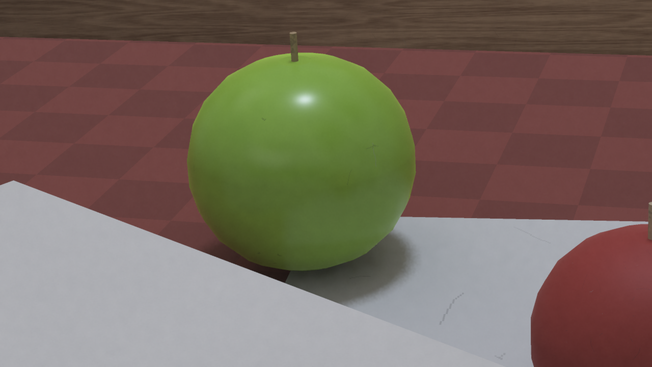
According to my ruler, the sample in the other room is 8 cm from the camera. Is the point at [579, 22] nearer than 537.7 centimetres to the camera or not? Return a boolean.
True
